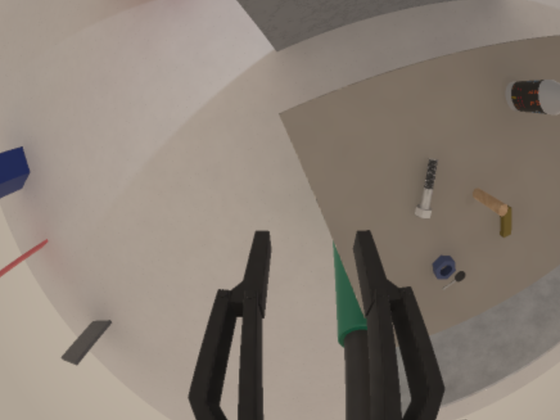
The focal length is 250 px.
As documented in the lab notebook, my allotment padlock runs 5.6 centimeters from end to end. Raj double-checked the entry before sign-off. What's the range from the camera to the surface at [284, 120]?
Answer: 32.8 centimeters
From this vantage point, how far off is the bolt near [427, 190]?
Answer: 31.2 centimeters
